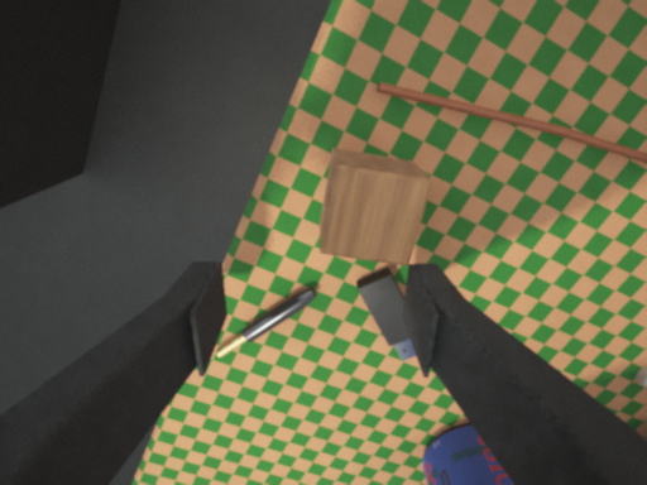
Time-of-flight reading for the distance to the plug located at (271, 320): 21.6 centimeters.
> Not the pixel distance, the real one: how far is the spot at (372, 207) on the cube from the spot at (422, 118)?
5.9 centimeters
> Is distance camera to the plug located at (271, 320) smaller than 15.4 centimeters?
no
